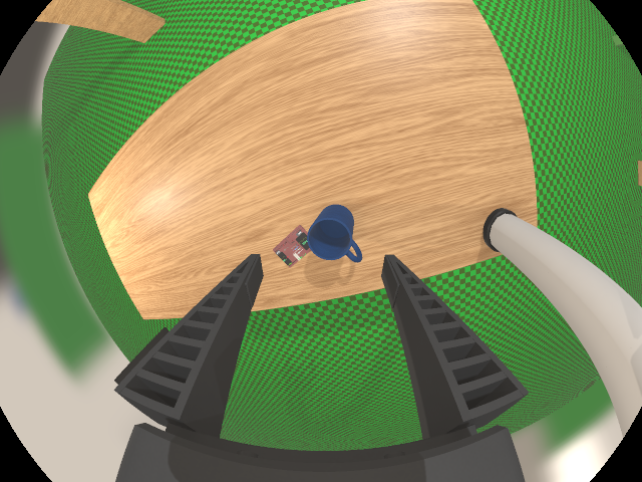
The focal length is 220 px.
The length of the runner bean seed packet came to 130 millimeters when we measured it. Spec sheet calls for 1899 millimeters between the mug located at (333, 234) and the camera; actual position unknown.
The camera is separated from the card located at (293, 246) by 454 millimeters.
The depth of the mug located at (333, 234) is 427 millimeters.
